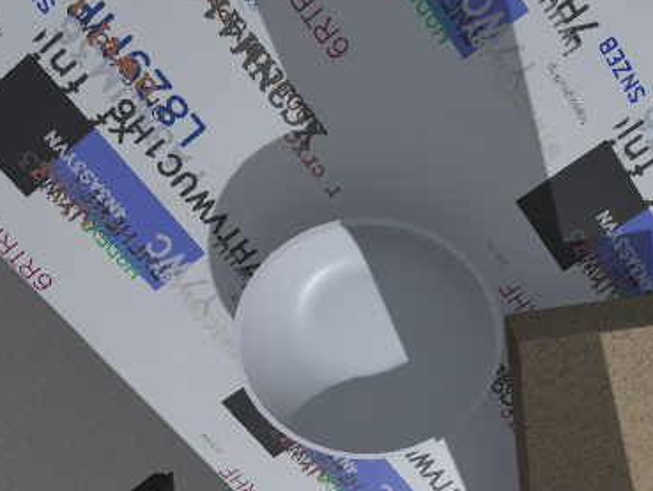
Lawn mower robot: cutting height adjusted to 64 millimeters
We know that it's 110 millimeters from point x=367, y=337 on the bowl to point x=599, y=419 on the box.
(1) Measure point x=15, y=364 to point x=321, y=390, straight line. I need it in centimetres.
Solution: 56.6
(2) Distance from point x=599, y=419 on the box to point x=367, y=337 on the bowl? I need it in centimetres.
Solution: 11
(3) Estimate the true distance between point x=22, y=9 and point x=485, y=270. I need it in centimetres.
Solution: 22.3
